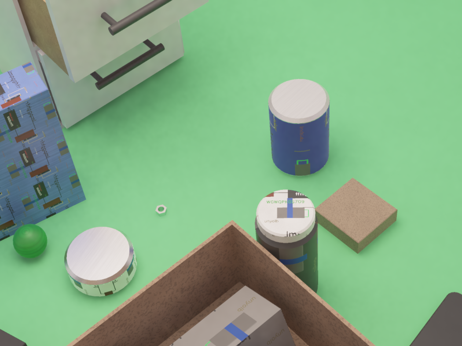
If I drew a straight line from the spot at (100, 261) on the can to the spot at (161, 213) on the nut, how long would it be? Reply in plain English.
approx 11.3 centimetres

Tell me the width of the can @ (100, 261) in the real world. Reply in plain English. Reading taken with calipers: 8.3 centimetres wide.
8.3 centimetres wide.

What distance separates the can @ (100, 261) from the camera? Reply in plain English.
Depth: 103.3 centimetres.

